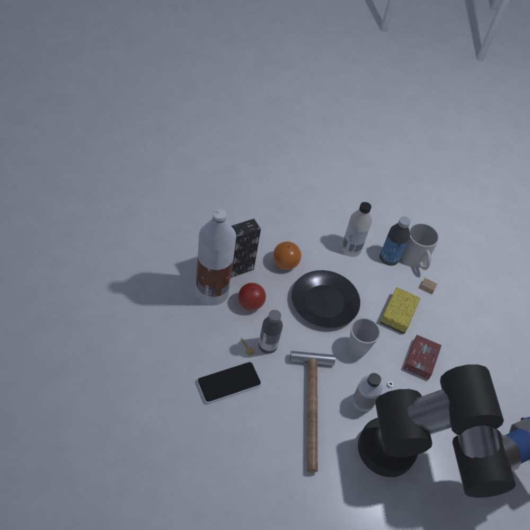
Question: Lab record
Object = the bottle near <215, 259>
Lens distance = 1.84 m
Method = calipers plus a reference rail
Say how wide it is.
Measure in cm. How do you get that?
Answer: Depth = 184.0 cm (as stated)
Endpoints: (198, 255), (233, 258)
Span in the image = sqrt((233 - 198)^2 + (258 - 255)^2) = 35 px
Focal length: about 690 px
Actual span = depth * span in the image / focal length = 184.0 * 35 / 690 = 9.3 cm
